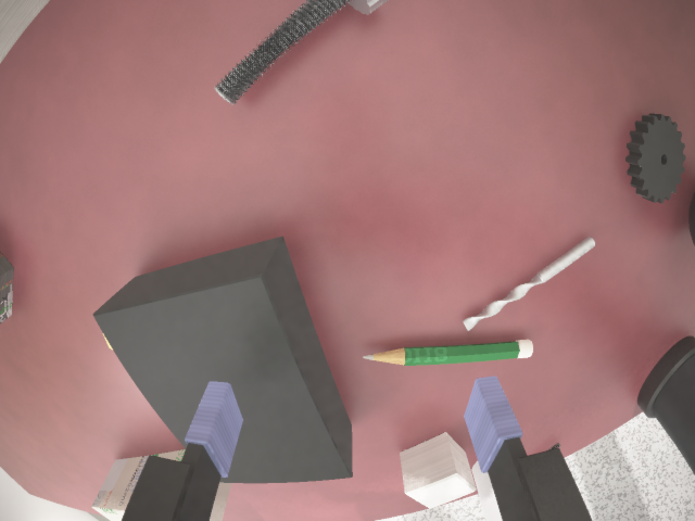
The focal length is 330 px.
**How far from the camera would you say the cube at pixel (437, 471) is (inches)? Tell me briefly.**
Maybe 7.2 inches.

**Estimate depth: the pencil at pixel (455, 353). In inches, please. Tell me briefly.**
Somewhere near 6.6 inches.

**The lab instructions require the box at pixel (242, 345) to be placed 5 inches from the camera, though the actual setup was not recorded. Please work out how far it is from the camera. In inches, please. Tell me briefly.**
Estimated at 4.9 inches.

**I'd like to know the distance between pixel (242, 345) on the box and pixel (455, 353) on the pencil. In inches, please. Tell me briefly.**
~4.3 inches

